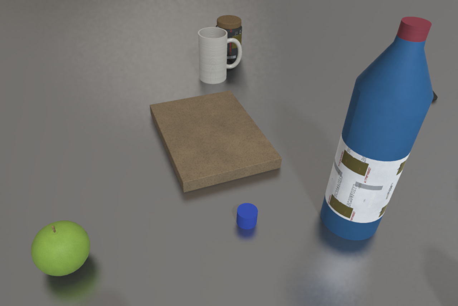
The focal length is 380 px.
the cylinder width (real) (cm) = 3
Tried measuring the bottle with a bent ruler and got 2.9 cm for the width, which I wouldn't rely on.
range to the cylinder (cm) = 56.3
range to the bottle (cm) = 44.4
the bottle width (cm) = 8.5
